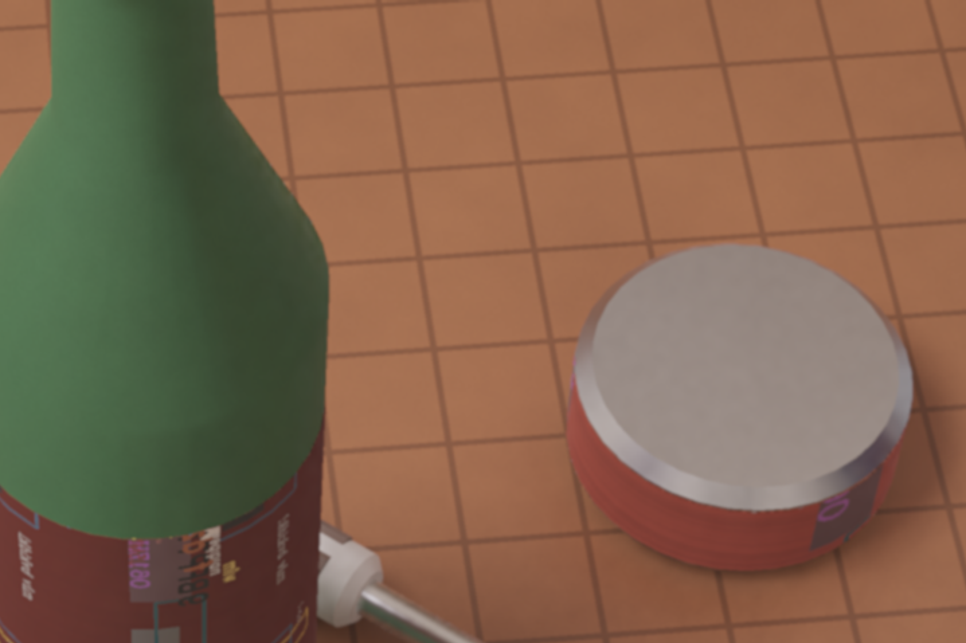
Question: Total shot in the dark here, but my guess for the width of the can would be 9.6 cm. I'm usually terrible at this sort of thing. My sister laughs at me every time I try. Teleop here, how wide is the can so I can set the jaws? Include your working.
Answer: Distance from the camera ~ 88.7 cm
Edges: (573, 375), (901, 440)
Apparent size = sqrt((901 - 573)**2 + (440 - 375)**2) = 334 px
Focal length ~ 3550 px
Actual size = distance from the camera * apparent size / focal length = 88.7 * 334 / 3550 = 8.3 cm
